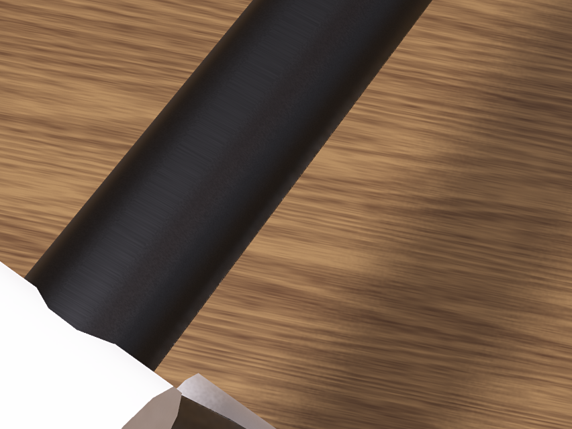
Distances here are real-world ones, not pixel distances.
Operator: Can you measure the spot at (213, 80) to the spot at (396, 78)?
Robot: 0.558 m
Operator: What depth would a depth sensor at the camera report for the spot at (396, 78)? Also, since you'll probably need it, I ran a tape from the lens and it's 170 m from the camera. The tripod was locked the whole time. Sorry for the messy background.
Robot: That 170 m doesn't fit this picture. I'd estimate 1.2 m.
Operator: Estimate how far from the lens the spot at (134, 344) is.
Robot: 0.602 m
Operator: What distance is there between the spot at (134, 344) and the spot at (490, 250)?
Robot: 0.578 m
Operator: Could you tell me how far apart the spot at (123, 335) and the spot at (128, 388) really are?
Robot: 0.025 m
